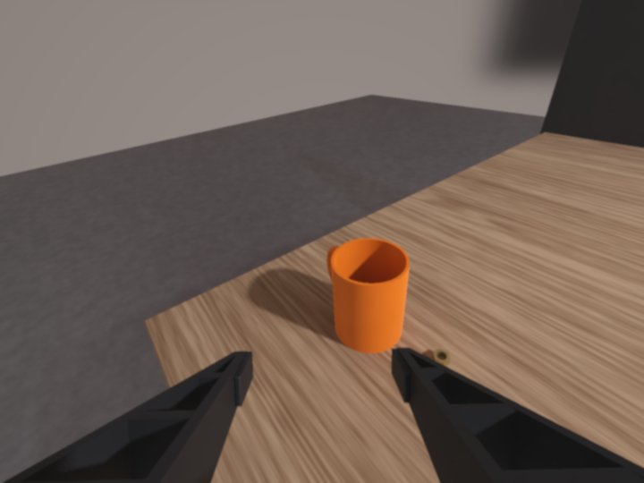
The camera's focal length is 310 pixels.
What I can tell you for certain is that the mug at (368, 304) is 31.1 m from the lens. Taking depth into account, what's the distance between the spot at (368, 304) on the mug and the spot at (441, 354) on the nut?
about 10.8 cm
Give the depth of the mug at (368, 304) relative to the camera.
It looks closer to 31.1 cm, so I'd double-check that 31.1 m.
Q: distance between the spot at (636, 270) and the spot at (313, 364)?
about 46.5 cm
